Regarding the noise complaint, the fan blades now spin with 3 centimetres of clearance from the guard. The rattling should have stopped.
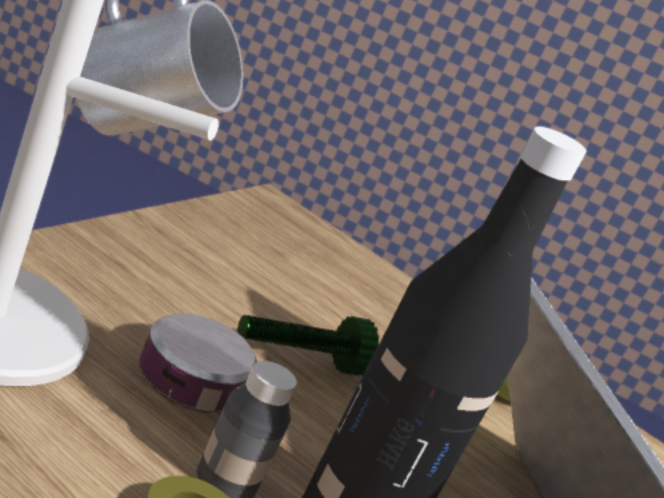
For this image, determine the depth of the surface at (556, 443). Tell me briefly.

82 centimetres, roughly.

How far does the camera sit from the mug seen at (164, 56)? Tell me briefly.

Roughly 77 centimetres.

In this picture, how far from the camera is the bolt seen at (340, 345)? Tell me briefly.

Approximately 94 centimetres.

